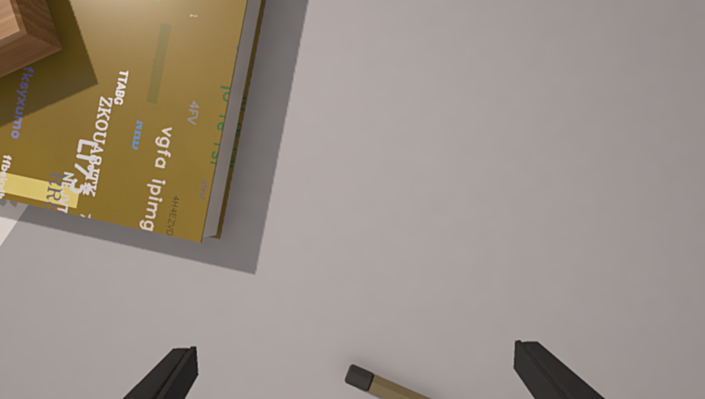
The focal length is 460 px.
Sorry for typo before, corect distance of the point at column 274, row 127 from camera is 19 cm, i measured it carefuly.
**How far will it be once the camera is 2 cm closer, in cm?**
17 cm.

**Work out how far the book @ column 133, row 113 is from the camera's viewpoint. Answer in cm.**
17.9 cm.

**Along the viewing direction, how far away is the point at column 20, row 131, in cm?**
18.5 cm.

